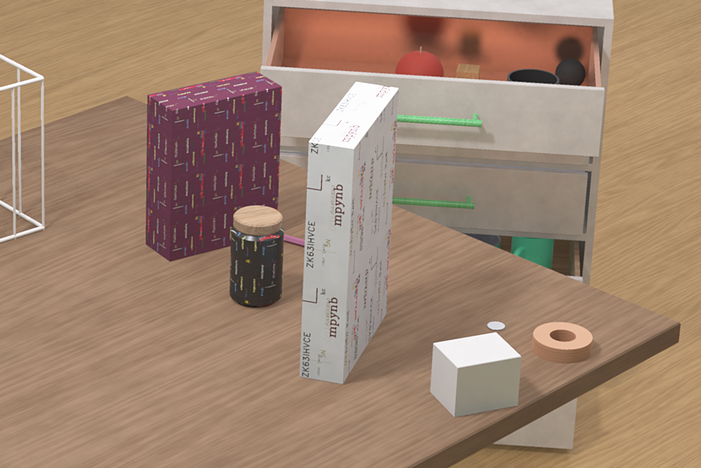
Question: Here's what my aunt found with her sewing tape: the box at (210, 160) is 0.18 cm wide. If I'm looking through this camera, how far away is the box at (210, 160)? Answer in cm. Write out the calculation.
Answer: 0.18 cm can't be right, so I'll go by the picture.
Physical span ≈ 17.5 cm
Endpoints: (146, 165), (279, 167)
Apparent span = sqrt((279 - 146)^2 + (167 - 165)^2) = 133 px
Focal length ≈ 2630 px
Distance from the camera = focal length * physical span / apparent span = 2630 * 17.5 / 133 = 346.1 cm
